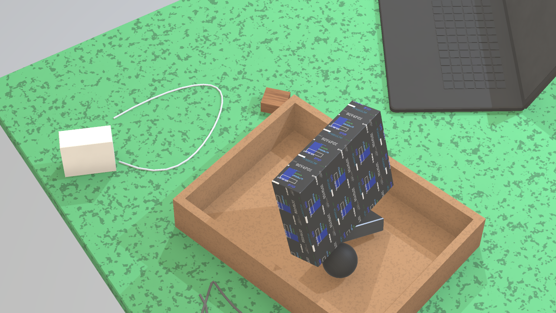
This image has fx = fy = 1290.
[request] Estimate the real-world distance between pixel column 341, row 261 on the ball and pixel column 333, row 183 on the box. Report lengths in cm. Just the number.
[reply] 14
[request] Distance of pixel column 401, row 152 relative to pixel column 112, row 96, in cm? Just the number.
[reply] 52
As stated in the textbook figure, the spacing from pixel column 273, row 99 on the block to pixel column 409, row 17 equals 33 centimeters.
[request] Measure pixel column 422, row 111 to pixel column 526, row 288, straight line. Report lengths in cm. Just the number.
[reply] 39
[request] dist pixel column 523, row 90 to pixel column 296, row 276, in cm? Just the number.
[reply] 55
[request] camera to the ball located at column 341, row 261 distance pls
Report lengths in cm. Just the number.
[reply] 198
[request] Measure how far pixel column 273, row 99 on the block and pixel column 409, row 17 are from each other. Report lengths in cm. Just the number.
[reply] 33
